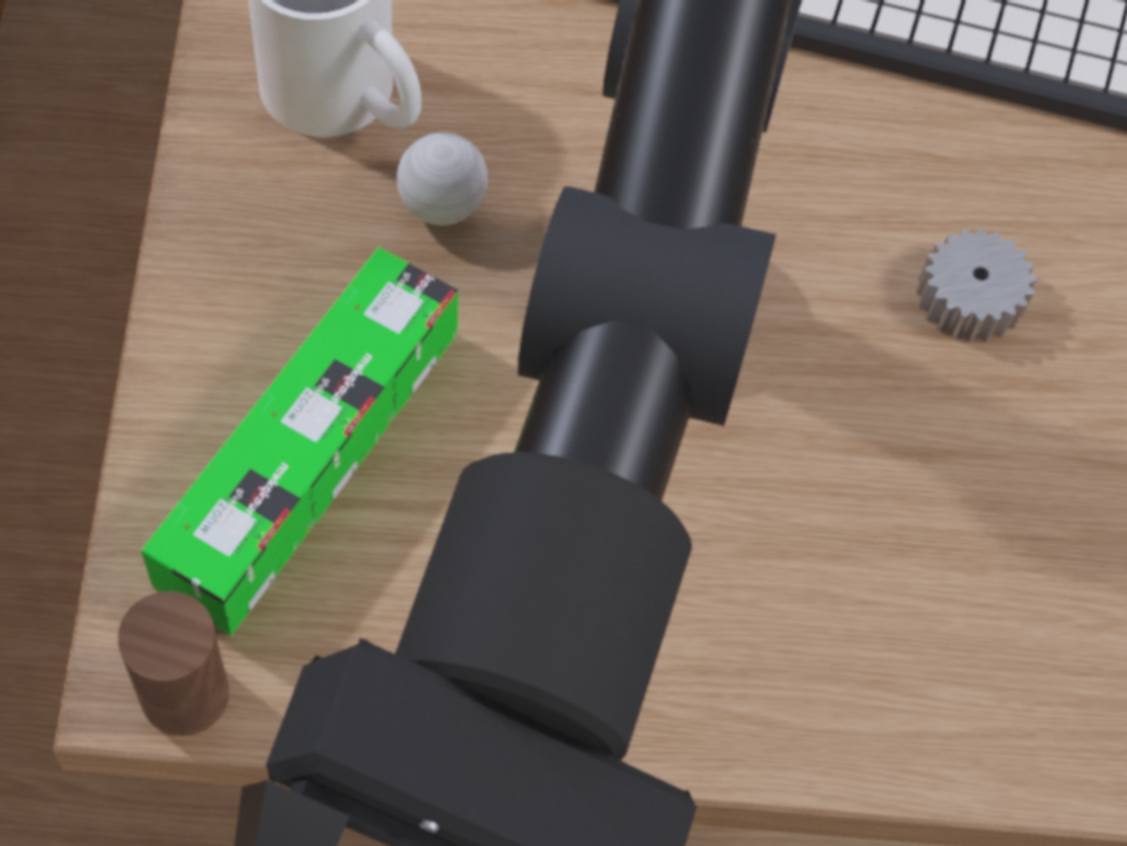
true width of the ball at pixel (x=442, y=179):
4.1 cm.
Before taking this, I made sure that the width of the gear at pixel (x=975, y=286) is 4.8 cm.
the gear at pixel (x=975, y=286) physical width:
4.8 cm.
